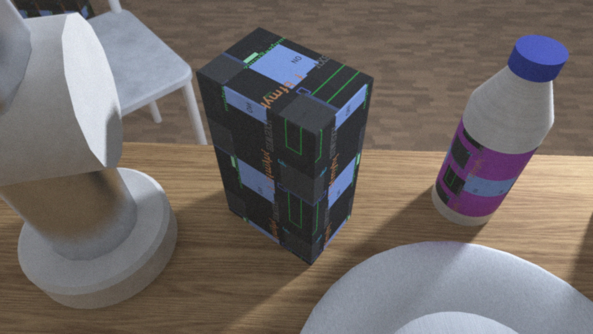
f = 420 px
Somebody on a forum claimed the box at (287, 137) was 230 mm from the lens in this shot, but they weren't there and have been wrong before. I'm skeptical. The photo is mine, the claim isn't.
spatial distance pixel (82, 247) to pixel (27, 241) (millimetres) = 59
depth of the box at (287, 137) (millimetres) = 238
